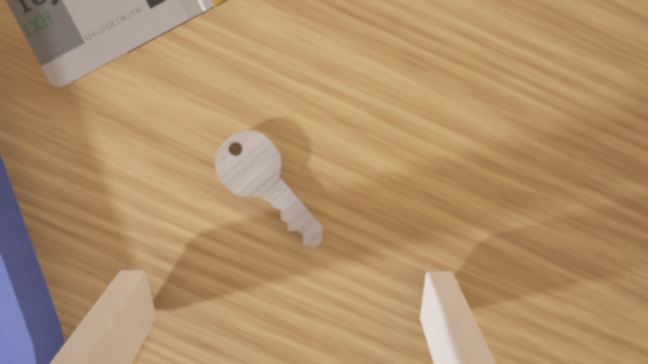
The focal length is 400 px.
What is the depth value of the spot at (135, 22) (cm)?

11.4 centimetres.

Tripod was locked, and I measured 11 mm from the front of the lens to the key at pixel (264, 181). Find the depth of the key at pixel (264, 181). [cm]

11 mm can't be right. It looks like about 11.3 centimetres.

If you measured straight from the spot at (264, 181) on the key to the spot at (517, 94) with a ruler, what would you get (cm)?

7.7 centimetres.

